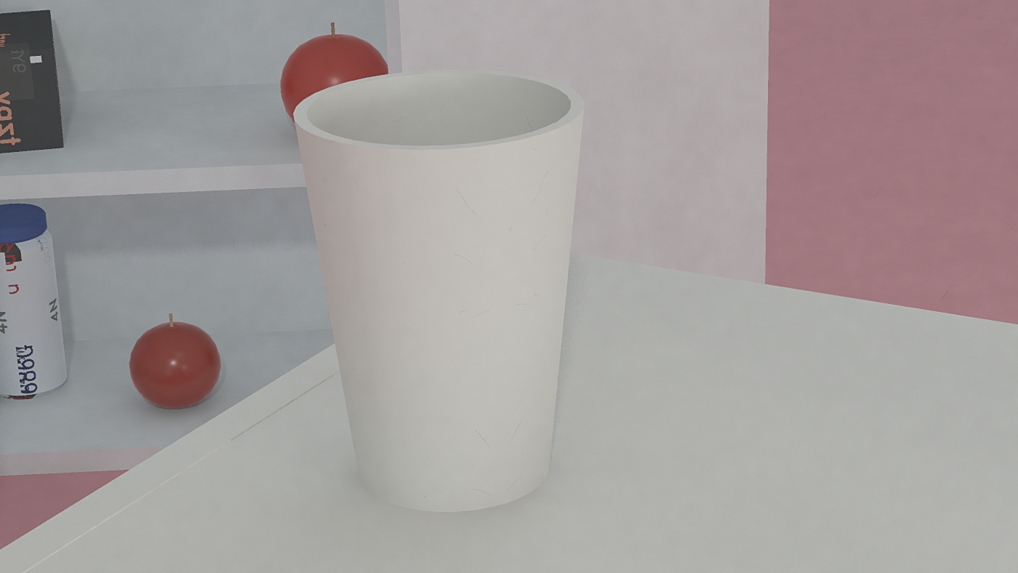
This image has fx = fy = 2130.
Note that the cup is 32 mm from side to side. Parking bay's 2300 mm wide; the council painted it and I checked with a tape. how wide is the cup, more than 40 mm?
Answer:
no
